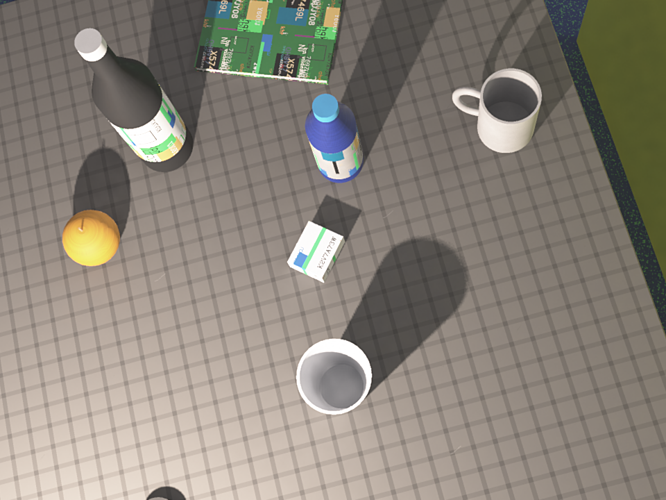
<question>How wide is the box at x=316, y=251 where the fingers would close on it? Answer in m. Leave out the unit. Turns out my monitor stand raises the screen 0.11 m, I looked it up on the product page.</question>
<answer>0.05</answer>
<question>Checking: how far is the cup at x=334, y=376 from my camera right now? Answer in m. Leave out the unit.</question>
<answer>1.18</answer>
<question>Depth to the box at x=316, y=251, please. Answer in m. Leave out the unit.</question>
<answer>1.2</answer>
